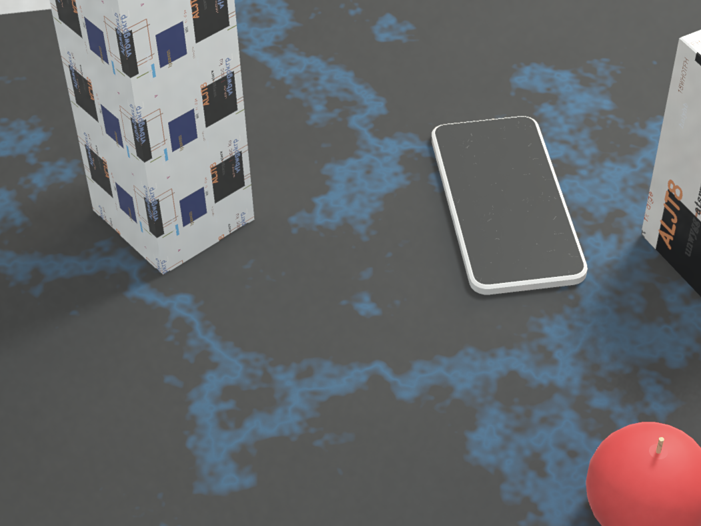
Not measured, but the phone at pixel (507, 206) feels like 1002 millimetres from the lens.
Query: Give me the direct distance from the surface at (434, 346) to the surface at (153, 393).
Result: The distance is about 160 millimetres.
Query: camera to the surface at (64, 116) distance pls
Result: It's 947 millimetres away.
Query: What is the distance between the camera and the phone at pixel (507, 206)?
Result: Depth: 872 millimetres.
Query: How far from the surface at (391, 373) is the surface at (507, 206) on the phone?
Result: It comes to 143 millimetres.
